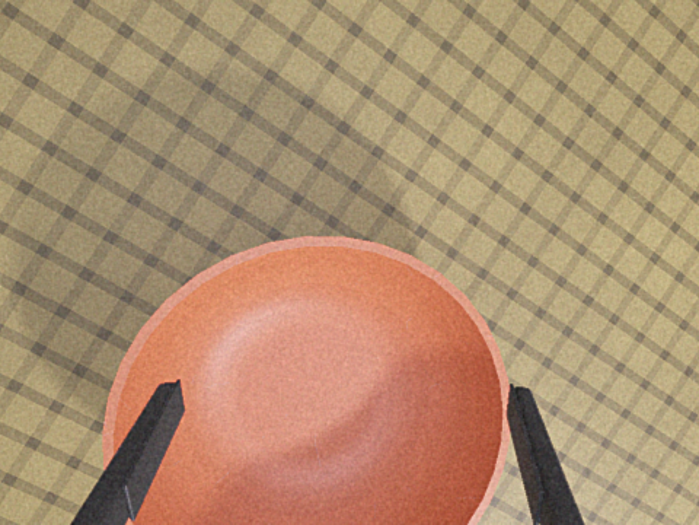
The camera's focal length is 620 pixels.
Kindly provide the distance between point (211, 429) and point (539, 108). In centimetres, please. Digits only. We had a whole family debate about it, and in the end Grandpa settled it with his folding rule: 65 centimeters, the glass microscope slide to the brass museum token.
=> 17.4
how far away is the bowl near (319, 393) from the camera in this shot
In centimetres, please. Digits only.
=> 23.7
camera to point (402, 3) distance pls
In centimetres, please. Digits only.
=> 22.3
